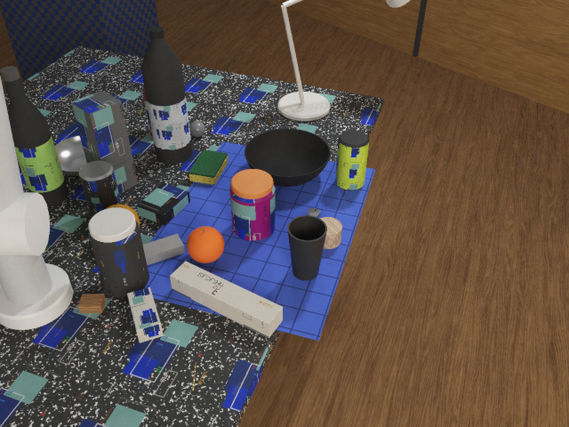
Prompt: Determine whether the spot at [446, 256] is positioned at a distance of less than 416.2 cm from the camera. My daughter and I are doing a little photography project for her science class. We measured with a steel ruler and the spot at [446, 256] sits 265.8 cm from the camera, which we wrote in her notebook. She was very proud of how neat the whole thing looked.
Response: yep

